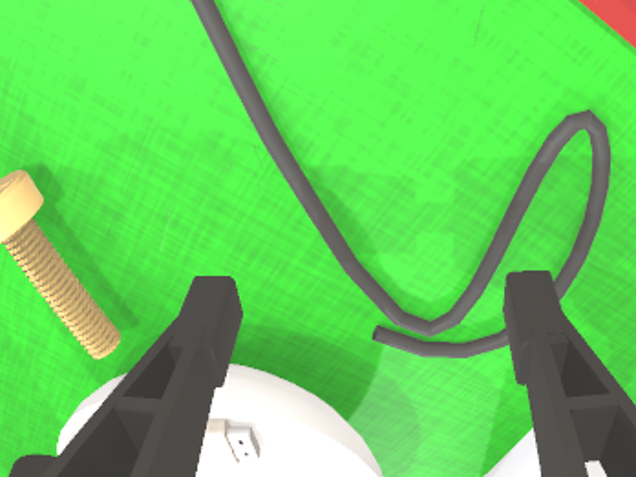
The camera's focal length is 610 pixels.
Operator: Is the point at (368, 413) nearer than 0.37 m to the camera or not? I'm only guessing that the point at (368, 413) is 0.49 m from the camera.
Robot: yep
